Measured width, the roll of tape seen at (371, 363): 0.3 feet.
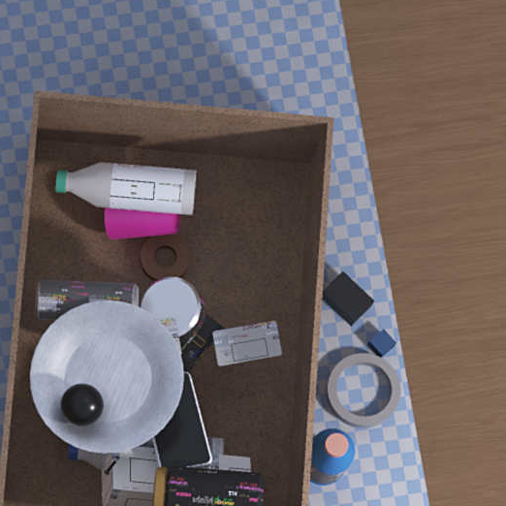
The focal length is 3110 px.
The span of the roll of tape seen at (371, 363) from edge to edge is 0.3 feet.
